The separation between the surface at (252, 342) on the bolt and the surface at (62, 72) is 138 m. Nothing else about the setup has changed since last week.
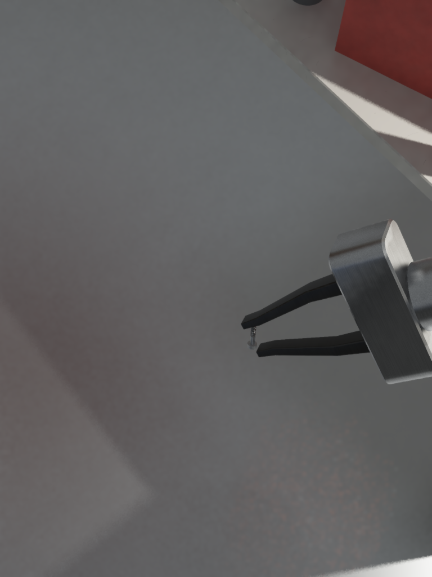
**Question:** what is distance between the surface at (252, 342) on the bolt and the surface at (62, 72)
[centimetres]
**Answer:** 138 m can't be right. It looks like about 138 centimeters.

